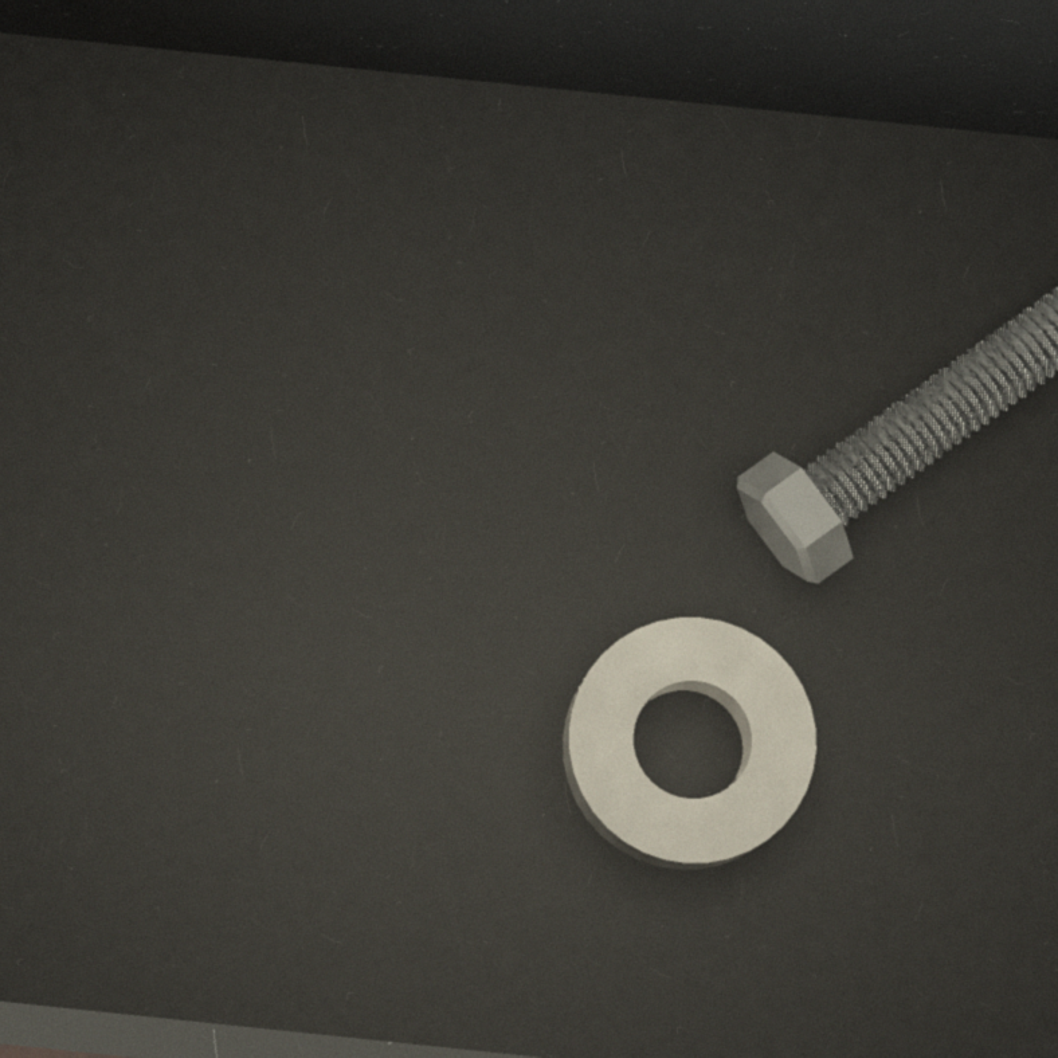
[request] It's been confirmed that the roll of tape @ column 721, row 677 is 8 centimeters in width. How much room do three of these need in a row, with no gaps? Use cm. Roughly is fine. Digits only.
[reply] 24
